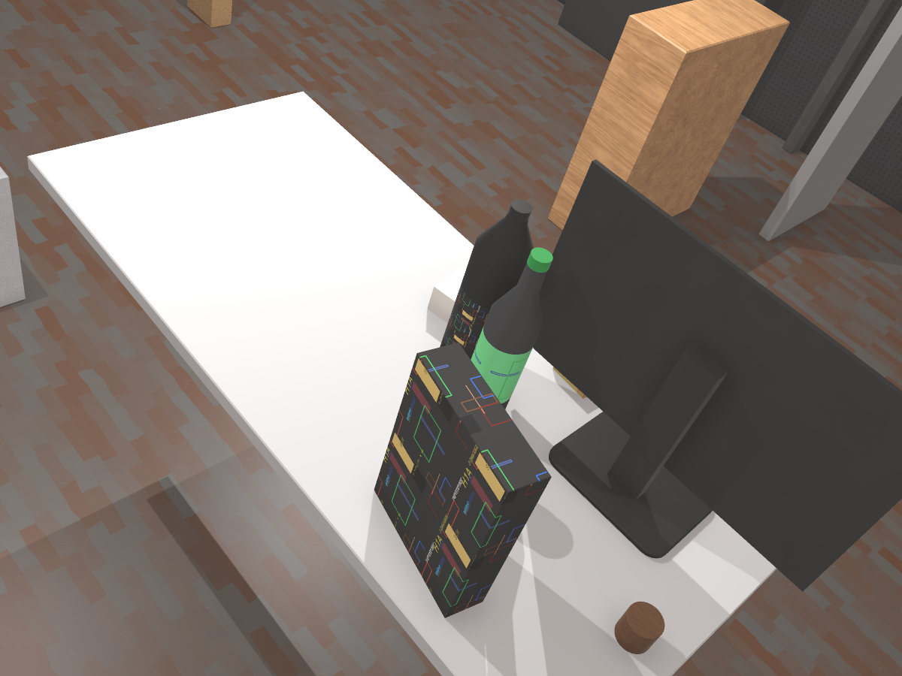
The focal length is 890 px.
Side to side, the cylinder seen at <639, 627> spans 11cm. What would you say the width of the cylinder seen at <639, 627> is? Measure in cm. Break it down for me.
Real span: about 11.0 cm, as given
No estimate is needed, so the answer is 11.0 cm.
